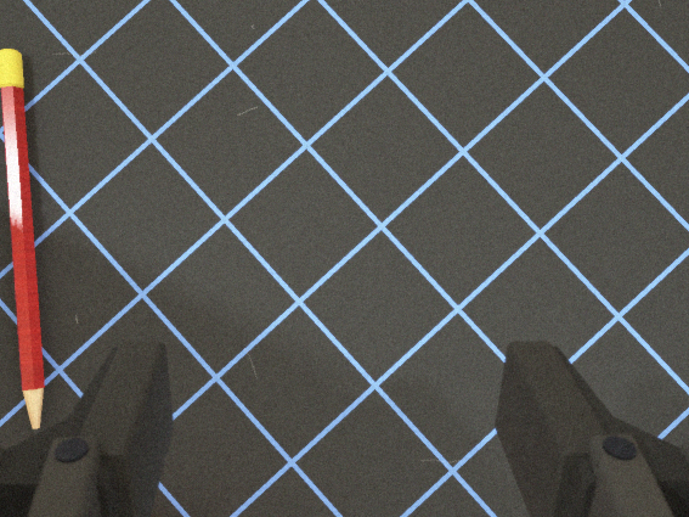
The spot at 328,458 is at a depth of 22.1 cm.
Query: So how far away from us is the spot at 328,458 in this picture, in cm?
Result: 22.1
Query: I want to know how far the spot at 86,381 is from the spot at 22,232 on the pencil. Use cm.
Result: 5.4
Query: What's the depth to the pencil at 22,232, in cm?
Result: 21.5
